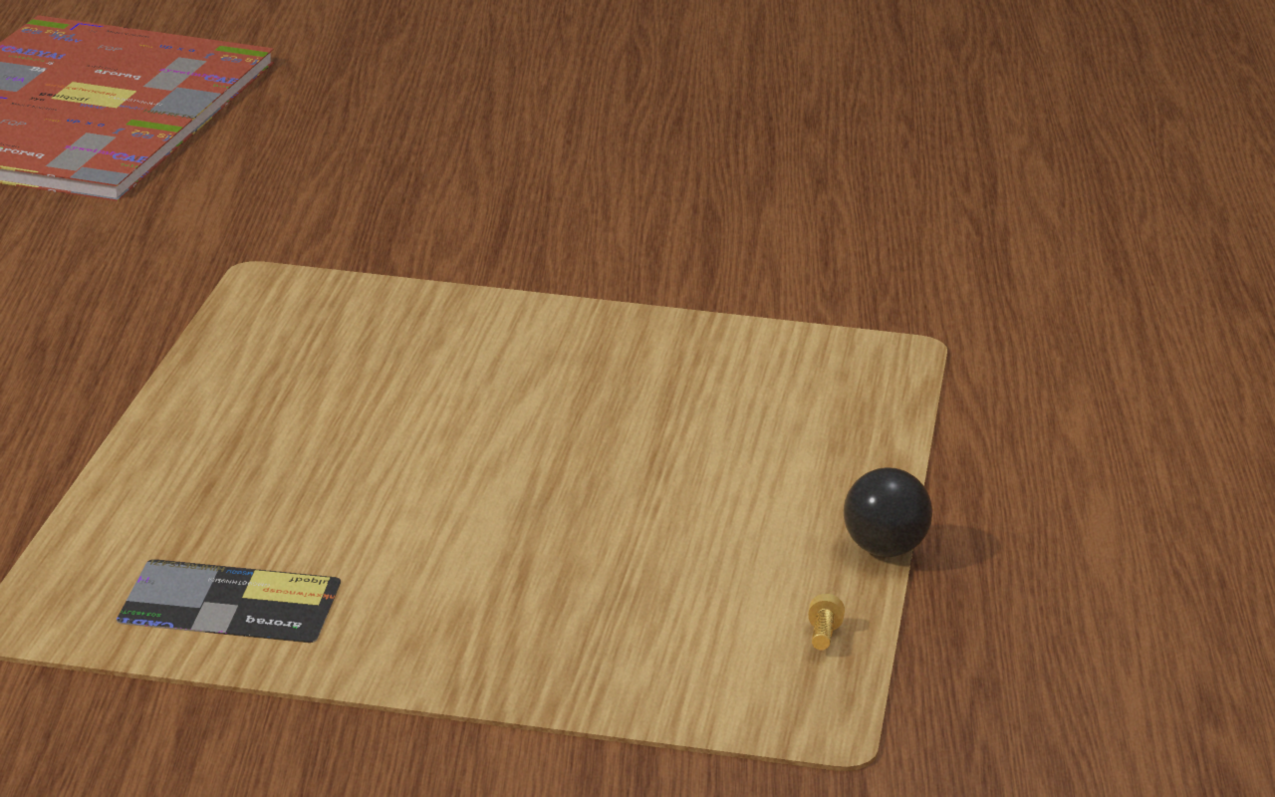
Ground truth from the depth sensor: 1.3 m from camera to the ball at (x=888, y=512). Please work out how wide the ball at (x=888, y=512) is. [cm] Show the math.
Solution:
Depth = 130.0 cm (as stated)
Edge pixels: (843, 512), (931, 512)
Size in the image = 931 − 843 = 88 px
Focal length ≈ 2940 px
Actual size = depth × size in the image ÷ focal length = 130.0 × 88 ÷ 2940 = 3.9 cm
